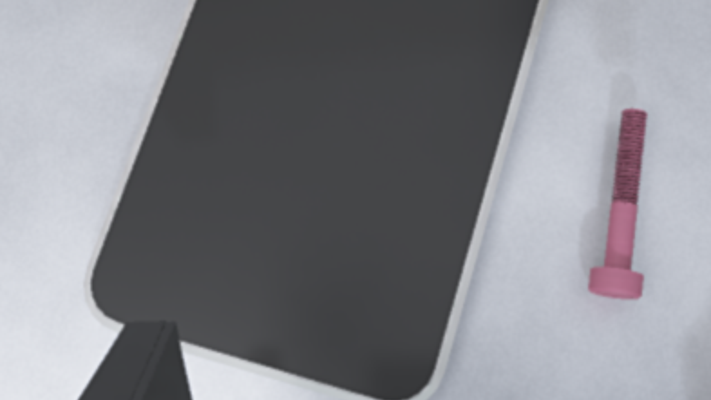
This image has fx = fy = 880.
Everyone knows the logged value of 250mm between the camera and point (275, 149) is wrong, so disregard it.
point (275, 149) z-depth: 192mm
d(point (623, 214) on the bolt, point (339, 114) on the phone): 65mm
